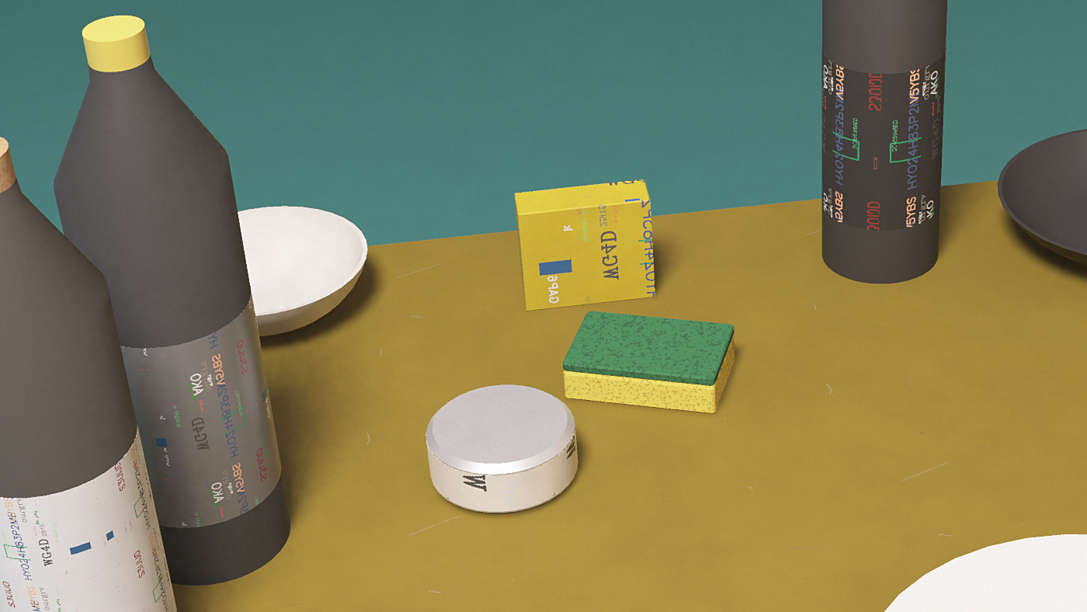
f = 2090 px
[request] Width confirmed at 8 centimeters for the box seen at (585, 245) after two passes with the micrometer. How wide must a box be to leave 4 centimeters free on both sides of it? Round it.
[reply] 16 centimeters.
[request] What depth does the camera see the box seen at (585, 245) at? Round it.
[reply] Roughly 126 centimeters.
